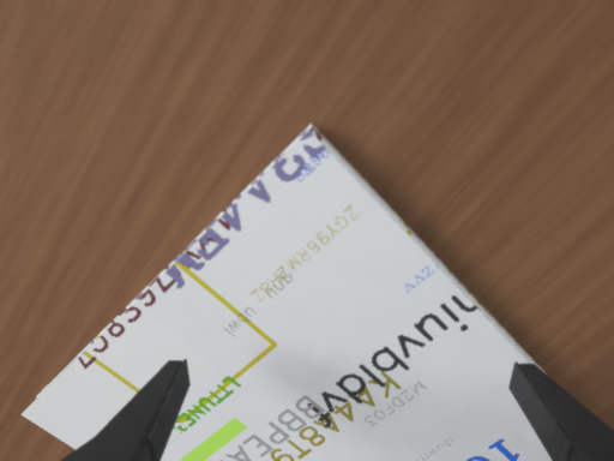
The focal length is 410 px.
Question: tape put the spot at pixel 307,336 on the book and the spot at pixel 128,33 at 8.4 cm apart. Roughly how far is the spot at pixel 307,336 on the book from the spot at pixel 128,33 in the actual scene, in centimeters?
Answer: 8.4 cm

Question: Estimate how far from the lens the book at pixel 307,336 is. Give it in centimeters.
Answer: 10.9 cm

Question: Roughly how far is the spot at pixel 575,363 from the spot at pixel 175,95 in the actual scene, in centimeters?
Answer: 13.3 cm

